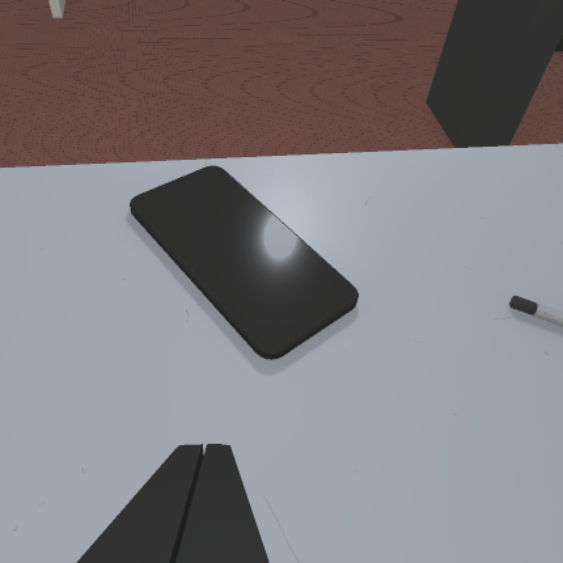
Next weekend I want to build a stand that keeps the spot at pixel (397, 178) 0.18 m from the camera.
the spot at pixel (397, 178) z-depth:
0.38 m
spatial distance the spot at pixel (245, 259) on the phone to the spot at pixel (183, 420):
0.1 m
